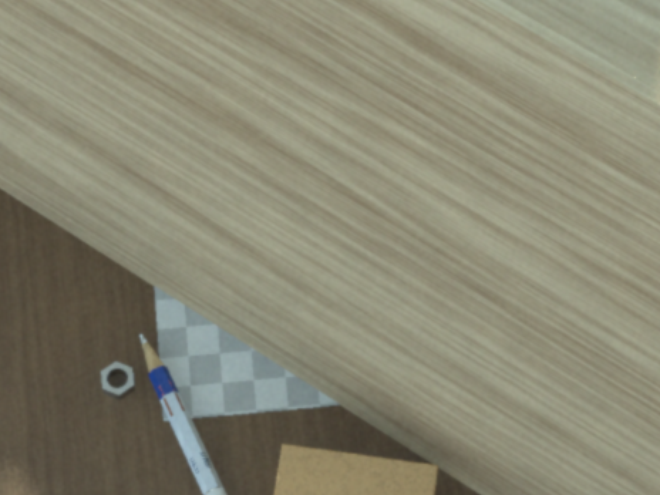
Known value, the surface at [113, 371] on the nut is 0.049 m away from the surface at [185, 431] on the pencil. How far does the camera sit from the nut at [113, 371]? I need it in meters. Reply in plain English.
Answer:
The camera is 1.114 m from the nut at [113, 371].
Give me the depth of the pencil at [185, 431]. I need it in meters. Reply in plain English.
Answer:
The camera is 1.096 m from the pencil at [185, 431].
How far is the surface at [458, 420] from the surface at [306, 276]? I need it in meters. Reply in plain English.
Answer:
0.099 m
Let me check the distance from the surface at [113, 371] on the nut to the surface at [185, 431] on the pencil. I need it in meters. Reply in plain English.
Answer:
Based on your figure, 0.049 m.
